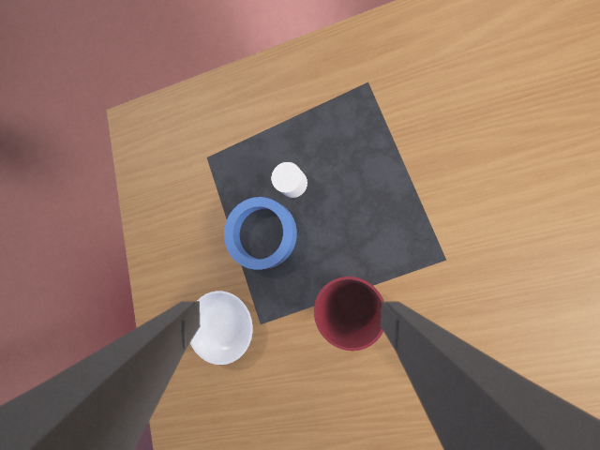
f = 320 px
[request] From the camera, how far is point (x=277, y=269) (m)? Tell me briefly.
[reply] Approximately 0.467m.
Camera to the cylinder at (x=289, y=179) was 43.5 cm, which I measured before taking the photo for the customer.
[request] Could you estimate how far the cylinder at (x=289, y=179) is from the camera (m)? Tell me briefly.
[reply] Depth: 0.435m.
